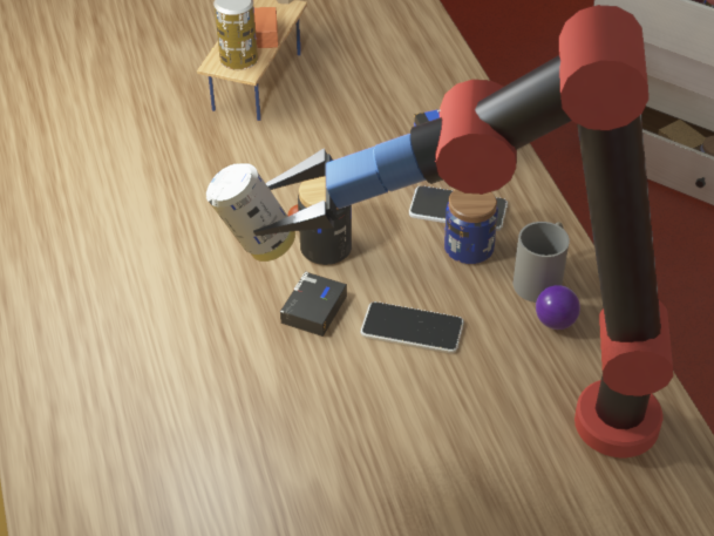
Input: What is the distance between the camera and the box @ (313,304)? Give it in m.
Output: Roughly 1.88 meters from the viewpoint.
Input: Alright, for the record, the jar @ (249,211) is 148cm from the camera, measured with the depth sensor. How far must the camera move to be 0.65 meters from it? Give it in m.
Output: That comes to 0.83 meters.
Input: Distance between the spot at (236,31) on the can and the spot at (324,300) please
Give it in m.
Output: Straight line: 0.52 meters.
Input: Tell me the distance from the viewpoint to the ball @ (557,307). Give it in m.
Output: 1.83 meters.
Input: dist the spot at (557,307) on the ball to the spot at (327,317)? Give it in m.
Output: Straight line: 0.34 meters.
